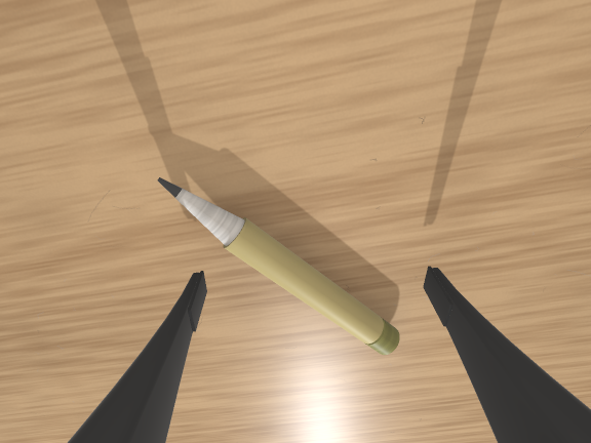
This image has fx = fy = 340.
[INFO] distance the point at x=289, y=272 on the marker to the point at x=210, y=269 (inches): 1.4
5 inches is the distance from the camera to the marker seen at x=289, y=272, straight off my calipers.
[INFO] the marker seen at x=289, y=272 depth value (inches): 5
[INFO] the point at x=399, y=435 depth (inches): 8.2
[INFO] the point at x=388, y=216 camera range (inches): 5.1
